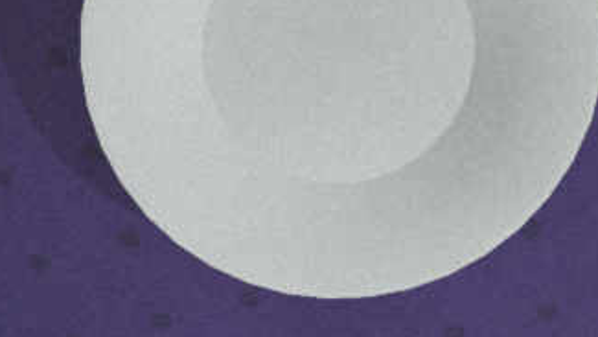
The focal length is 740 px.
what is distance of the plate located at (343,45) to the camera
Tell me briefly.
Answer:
Depth: 232 millimetres.
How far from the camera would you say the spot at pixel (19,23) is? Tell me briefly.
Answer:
Roughly 235 millimetres from the viewpoint.
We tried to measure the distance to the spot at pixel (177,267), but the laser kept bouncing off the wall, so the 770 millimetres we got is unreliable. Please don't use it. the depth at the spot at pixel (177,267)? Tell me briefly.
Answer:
265 millimetres.
